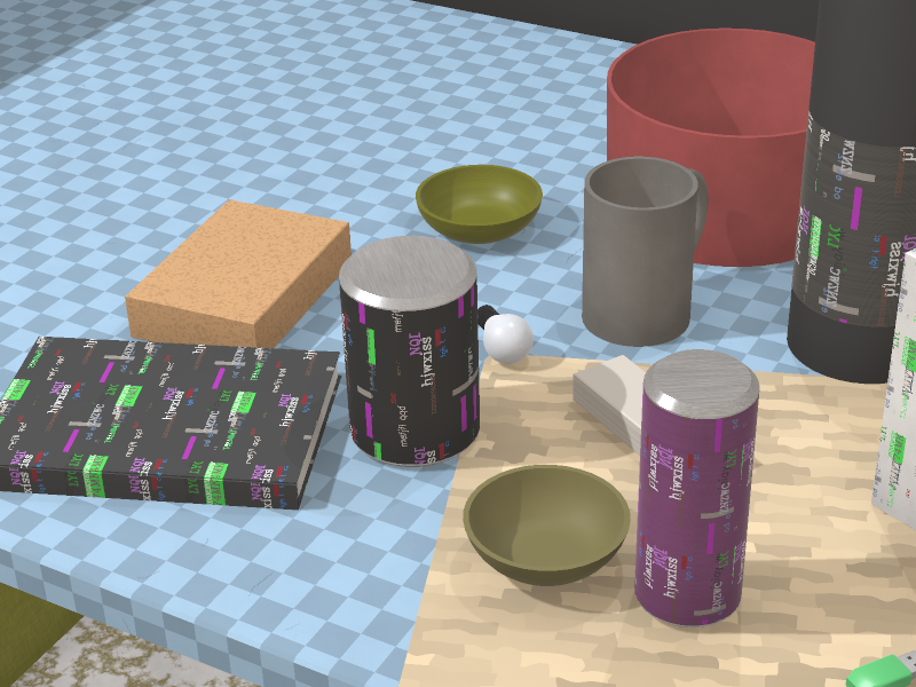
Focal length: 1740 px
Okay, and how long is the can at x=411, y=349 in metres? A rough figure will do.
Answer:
~0.13m
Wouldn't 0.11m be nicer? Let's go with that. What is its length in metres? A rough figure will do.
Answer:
~0.13m
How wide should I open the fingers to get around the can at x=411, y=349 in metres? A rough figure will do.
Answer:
~0.07m
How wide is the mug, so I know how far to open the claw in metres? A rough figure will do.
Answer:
~0.07m
